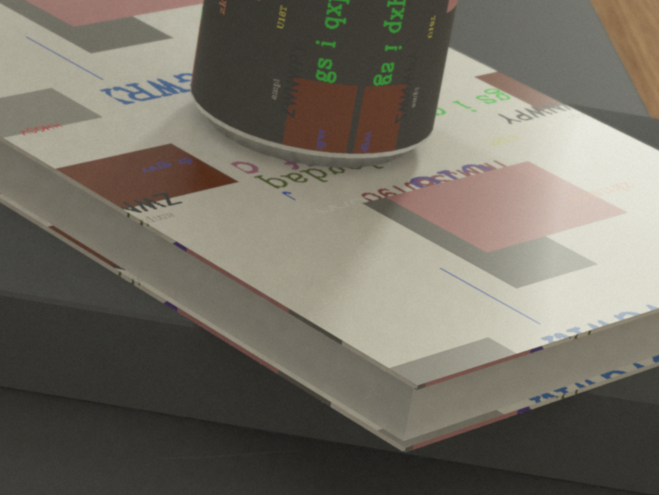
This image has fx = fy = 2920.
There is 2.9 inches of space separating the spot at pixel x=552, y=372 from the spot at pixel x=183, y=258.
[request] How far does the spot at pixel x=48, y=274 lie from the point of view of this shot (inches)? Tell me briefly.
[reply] The depth of the spot at pixel x=48, y=274 is 22.3 inches.
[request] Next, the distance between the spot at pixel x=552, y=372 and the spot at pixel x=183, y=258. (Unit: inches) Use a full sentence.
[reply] Measured in 3D, the distance from the spot at pixel x=552, y=372 to the spot at pixel x=183, y=258 is 2.9 inches.
